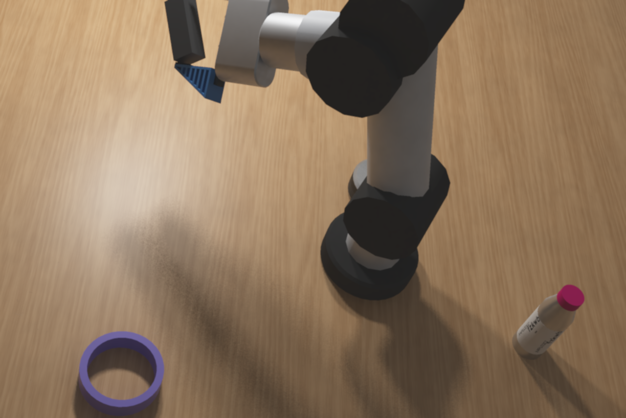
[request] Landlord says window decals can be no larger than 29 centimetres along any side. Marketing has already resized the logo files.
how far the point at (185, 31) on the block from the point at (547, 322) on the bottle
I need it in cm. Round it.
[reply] That's roughly 57 centimetres.
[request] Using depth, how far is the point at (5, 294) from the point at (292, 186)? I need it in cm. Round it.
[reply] Straight line: 41 centimetres.
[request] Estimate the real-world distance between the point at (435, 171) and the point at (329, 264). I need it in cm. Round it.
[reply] Approximately 19 centimetres.
